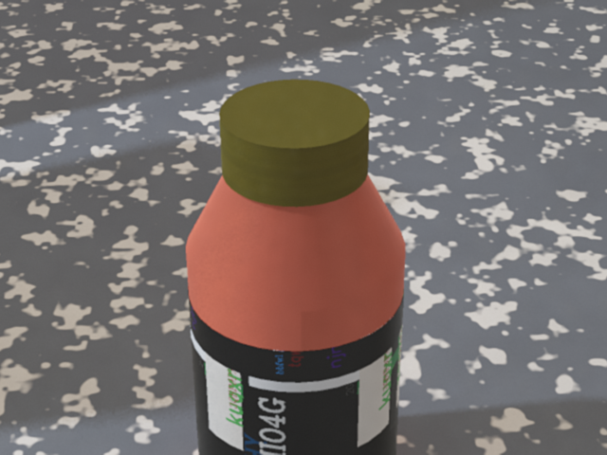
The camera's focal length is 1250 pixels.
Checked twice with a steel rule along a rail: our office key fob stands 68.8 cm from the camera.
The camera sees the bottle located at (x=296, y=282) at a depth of 24.7 cm.
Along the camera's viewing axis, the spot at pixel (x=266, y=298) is 24.8 cm out.
